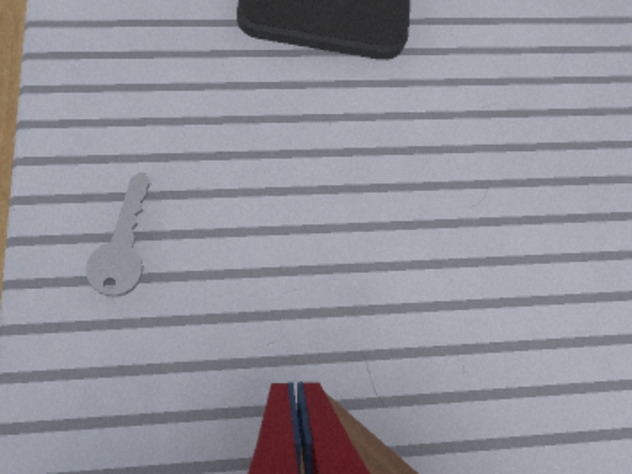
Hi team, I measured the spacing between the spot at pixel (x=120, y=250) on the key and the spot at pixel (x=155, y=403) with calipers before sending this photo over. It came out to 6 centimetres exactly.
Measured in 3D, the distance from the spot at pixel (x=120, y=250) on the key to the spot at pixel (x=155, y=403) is 6 centimetres.
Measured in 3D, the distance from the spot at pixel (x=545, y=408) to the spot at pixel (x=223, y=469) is 13 centimetres.
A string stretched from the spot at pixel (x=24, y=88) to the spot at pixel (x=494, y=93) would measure 22 centimetres.
